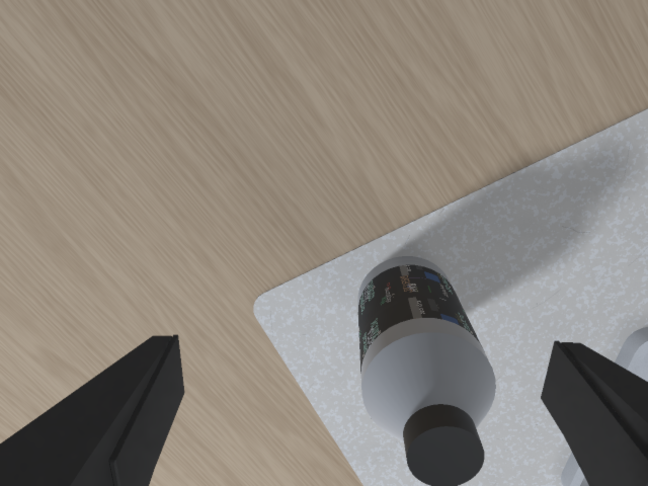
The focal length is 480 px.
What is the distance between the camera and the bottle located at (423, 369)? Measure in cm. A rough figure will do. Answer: 21 cm.
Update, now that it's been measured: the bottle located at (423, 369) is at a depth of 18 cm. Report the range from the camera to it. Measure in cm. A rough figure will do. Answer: 18 cm.
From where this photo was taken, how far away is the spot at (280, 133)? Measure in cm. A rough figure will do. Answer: 25 cm.
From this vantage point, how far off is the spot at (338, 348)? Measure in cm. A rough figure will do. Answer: 29 cm.
